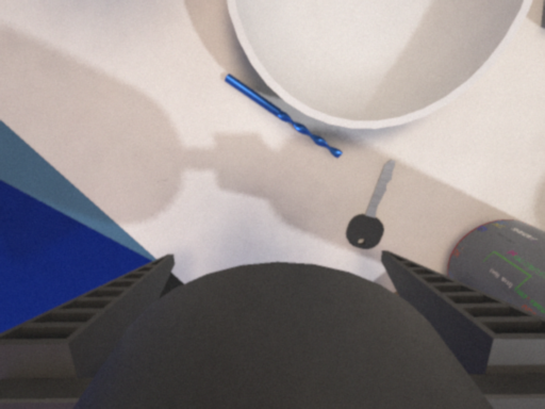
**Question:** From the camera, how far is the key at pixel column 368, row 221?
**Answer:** 15.9 cm

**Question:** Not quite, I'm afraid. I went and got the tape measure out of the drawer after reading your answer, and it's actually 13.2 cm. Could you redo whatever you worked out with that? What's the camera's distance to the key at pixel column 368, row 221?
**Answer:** 13.2 cm

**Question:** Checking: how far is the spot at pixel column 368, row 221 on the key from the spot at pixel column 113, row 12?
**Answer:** 13.5 cm

